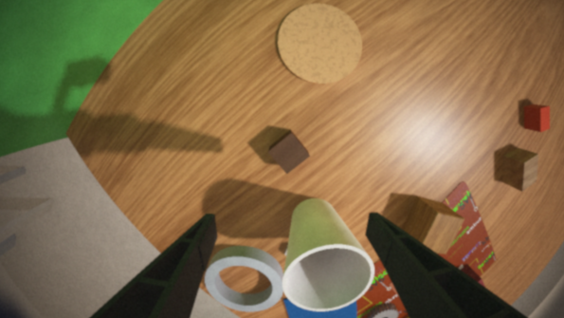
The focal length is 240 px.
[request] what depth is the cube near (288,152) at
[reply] 0.227 m.
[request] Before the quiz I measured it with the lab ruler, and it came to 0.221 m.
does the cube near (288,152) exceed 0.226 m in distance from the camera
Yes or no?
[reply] No.
